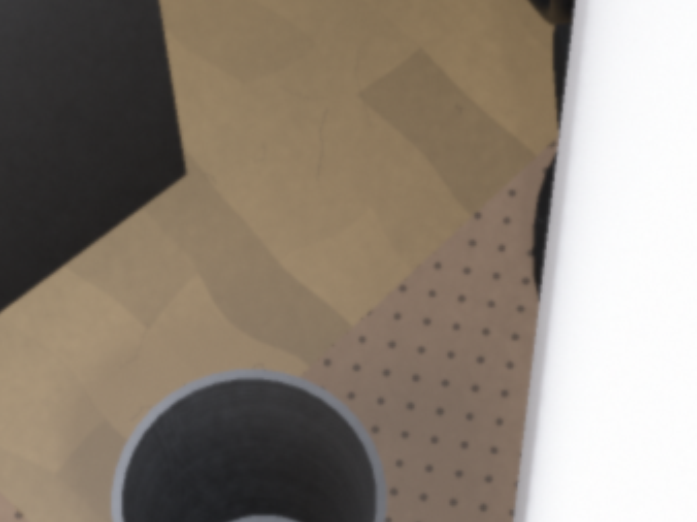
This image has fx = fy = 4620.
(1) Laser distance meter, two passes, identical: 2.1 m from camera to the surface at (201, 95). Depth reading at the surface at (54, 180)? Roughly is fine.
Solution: The camera sees the surface at (54, 180) at a depth of 1.9 m.
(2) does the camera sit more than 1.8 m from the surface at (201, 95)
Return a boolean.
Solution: True
